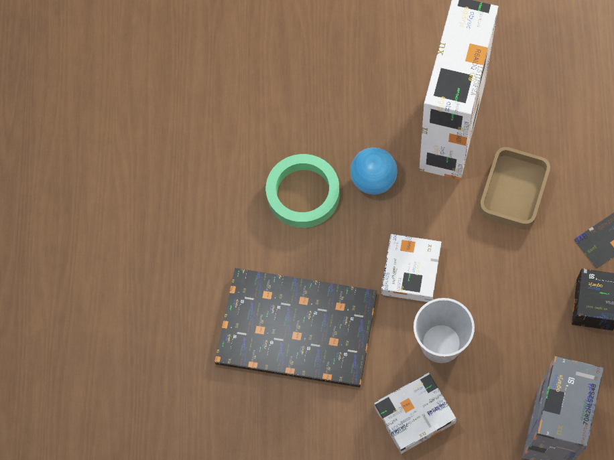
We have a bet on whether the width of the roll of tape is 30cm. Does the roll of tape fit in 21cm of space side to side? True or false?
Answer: True.
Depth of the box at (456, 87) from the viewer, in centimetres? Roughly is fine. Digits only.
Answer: 160
